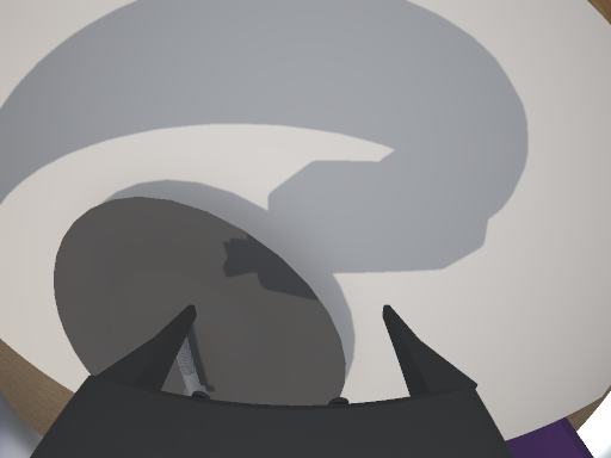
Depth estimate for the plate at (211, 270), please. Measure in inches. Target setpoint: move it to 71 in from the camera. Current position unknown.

6

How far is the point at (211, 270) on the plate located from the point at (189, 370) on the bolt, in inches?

3

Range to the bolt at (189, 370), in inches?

6

